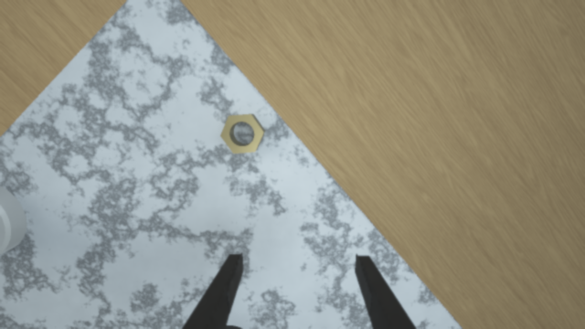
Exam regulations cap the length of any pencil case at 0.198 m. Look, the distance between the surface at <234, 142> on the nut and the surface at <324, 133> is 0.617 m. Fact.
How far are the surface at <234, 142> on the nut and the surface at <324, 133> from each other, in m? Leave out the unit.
0.617
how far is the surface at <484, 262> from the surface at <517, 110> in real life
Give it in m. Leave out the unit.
0.532
